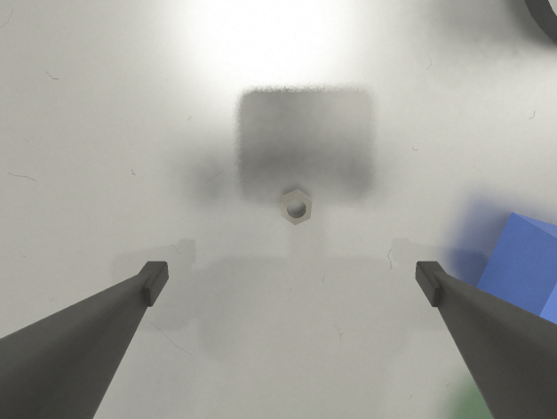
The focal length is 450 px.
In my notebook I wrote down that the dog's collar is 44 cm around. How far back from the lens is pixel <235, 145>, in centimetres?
about 19 cm
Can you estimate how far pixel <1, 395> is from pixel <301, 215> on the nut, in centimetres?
about 14 cm
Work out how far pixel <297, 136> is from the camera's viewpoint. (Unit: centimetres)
about 19 cm
